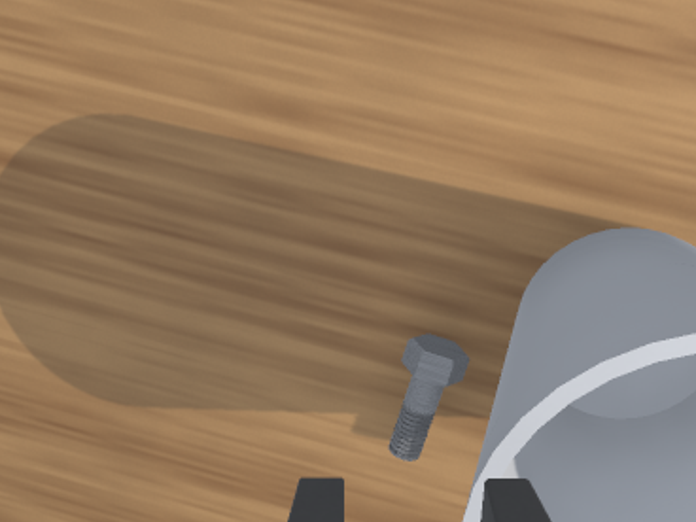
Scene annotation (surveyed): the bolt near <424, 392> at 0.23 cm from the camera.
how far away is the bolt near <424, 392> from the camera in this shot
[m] That 0.23 cm doesn't fit this picture. I'd estimate 0.226 m.
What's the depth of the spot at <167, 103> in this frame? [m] approximately 0.229 m
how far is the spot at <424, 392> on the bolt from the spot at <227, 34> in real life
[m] approximately 0.111 m
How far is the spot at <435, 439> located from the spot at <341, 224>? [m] approximately 0.072 m
